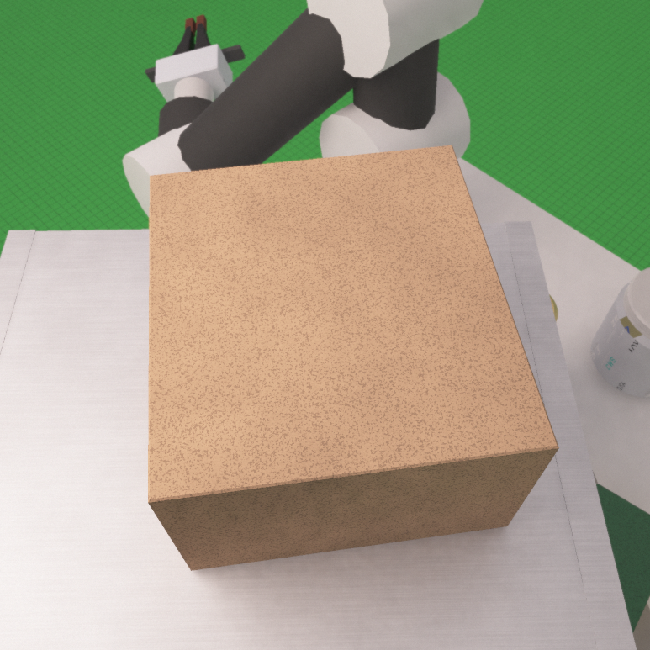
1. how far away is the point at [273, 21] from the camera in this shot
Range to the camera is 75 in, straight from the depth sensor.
75 in
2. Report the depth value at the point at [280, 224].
9.4 in
